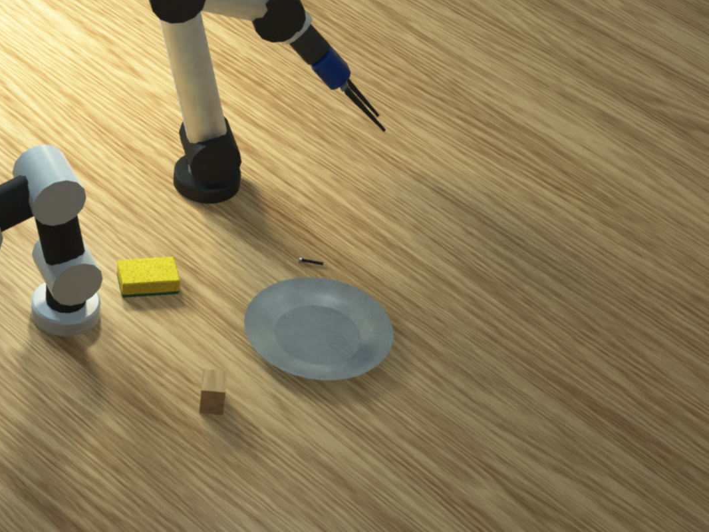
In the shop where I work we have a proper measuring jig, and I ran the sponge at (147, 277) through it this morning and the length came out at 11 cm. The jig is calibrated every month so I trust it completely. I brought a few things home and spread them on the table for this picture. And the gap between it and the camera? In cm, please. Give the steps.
True size ≈ 11.0 cm, as given
Opposite edges: (118, 279), (178, 275)
Size in pixels = √((178 − 118)² + (279 − 275)²) = 60 px
Focal length ≈ 1790 px
Distance = focal length × true size ÷ size in pixels = 1790 × 11.0 ÷ 60 = 328.2 cm
